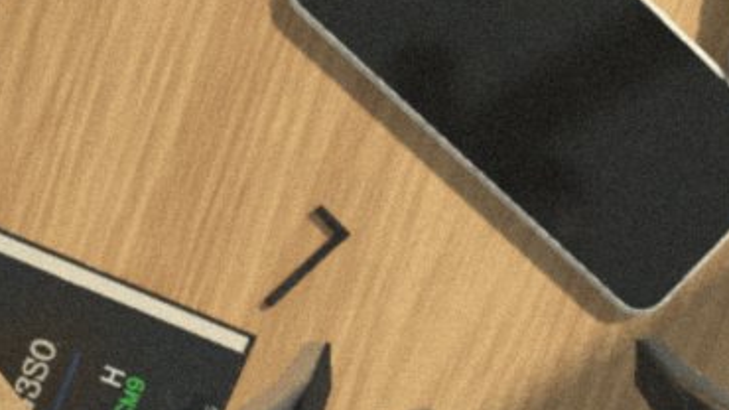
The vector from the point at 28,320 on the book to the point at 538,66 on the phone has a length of 158 millimetres.
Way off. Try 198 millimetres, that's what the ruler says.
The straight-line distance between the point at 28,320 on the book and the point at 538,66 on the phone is 198 millimetres.
